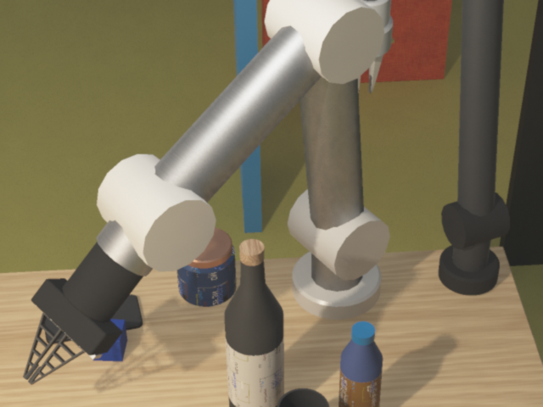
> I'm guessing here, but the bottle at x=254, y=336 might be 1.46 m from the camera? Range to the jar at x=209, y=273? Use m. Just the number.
1.64
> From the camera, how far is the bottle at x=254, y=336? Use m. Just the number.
1.39
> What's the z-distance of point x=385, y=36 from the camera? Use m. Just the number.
1.8
